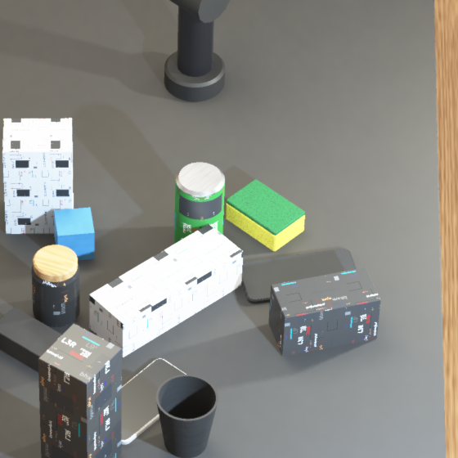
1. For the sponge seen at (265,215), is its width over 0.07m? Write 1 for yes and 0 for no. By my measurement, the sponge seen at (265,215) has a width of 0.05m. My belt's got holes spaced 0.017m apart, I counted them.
0.
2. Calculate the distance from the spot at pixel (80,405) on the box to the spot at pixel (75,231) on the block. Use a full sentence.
A straight line from the spot at pixel (80,405) on the box to the spot at pixel (75,231) on the block would be 0.31m long.
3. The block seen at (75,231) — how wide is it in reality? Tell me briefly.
The width of the block seen at (75,231) is 0.04m.
